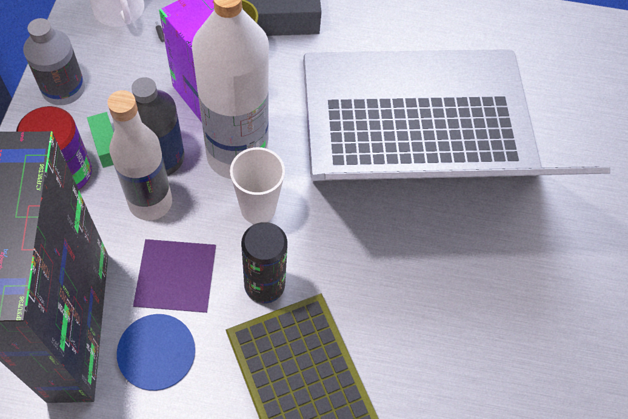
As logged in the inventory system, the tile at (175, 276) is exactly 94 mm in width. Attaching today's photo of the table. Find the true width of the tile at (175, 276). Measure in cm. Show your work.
Actual size = 9.4 cm (as stated)
So the width is 9.4 cm.
